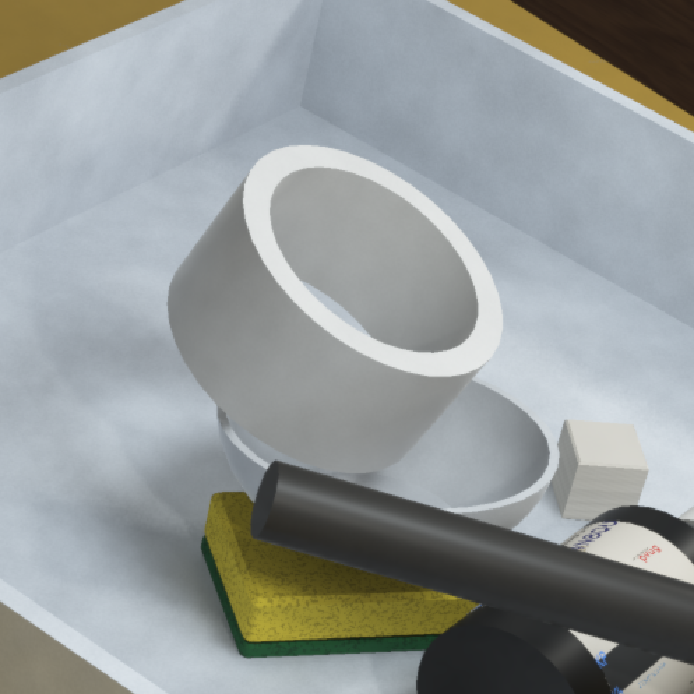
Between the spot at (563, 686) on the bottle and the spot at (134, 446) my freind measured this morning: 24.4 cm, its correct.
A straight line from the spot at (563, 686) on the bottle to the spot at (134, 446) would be 24.4 cm long.
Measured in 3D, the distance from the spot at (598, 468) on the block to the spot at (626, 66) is 179 cm.
